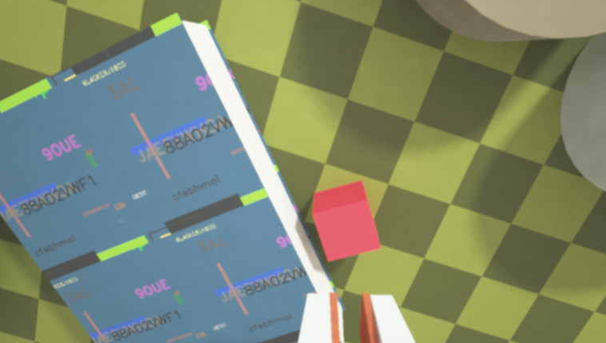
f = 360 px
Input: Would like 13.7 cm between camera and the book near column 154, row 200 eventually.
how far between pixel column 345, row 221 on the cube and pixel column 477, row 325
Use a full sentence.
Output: Taking depth into account, pixel column 345, row 221 on the cube and pixel column 477, row 325 are 12 cm apart.
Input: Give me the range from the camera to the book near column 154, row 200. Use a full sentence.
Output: The book near column 154, row 200 sits 16.4 cm from the camera.
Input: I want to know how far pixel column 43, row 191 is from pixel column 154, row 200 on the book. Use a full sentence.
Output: Measured in 3D, the distance from pixel column 154, row 200 on the book to pixel column 43, row 191 is 5.1 cm.
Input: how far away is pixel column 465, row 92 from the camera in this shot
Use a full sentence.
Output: Pixel column 465, row 92 sits 17.2 cm from the camera.
